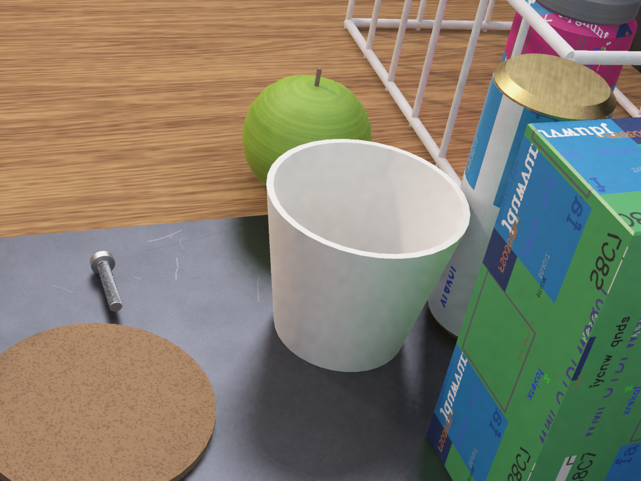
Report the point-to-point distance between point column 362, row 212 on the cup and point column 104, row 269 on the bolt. 12.5 cm
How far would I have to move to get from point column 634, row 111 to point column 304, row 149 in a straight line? 33.4 cm
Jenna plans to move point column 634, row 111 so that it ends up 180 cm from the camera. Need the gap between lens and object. 70.5 cm
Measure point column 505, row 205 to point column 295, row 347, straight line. 13.9 cm
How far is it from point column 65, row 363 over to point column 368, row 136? 20.5 cm
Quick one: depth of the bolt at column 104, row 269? 47.8 cm
